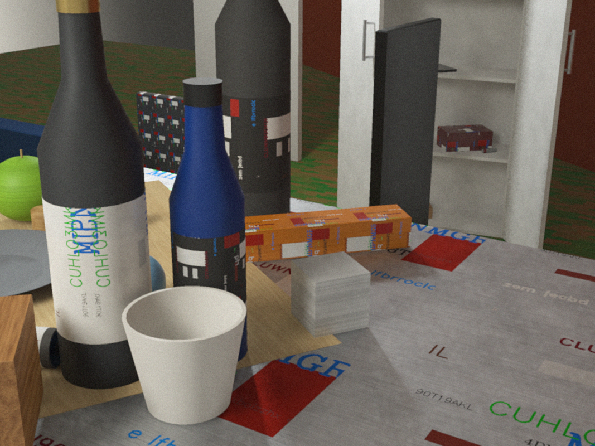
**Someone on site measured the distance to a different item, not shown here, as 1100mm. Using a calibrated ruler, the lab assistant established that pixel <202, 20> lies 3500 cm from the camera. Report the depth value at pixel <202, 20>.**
Roughly 3475mm. The 3500 cm figure must have the wrong number or unit.

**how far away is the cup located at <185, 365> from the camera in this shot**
566mm

